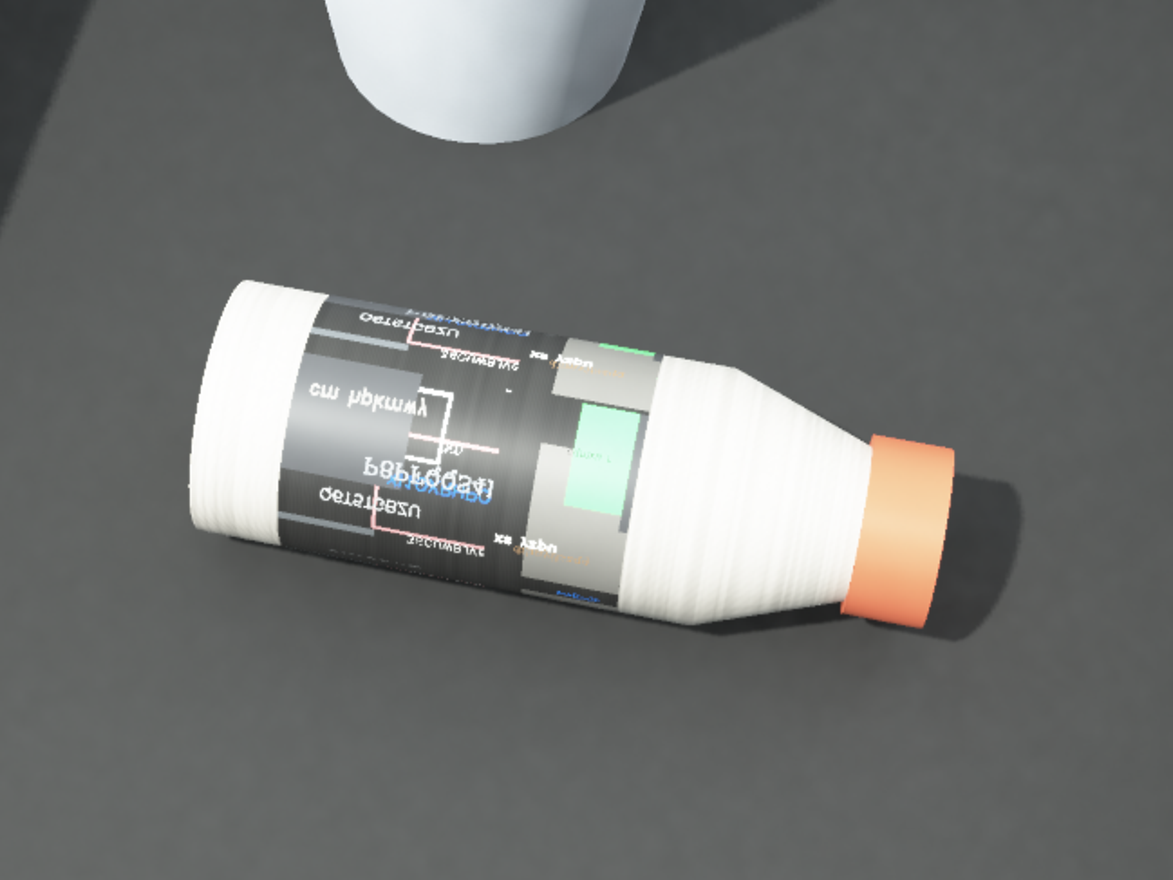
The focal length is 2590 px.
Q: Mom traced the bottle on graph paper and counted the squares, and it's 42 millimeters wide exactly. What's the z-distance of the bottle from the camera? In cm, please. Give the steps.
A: Real span ≈ 4.2 cm, as given
Edges: (547, 596), (595, 343)
Span in the image = √((595 - 547)² + (596 - 343)²) = 258 px
Distance = focal length × real span / span in the image = 2590 × 4.2 / 258 = 42.2 cm
